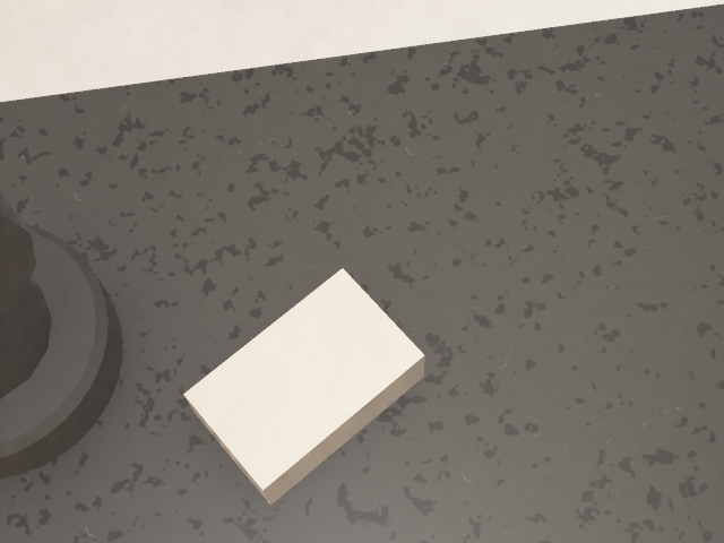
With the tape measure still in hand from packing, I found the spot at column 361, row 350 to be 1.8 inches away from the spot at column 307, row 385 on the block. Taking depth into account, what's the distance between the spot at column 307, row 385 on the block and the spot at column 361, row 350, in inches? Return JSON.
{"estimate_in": 1.8}
